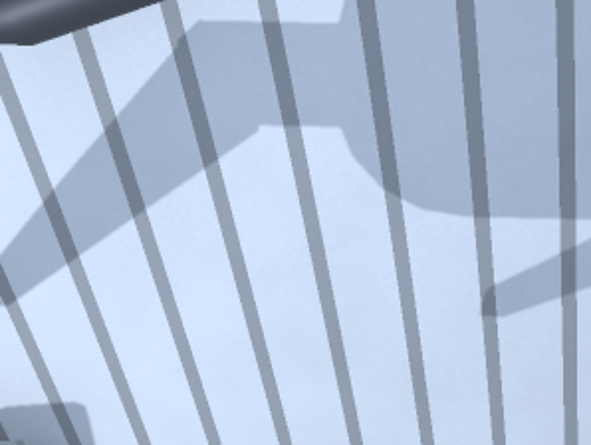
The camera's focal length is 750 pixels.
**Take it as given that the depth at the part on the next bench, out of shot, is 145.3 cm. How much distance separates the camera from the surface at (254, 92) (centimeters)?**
14.3 cm

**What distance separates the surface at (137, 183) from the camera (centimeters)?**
14.9 cm

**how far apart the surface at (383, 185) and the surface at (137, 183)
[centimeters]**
4.9 cm

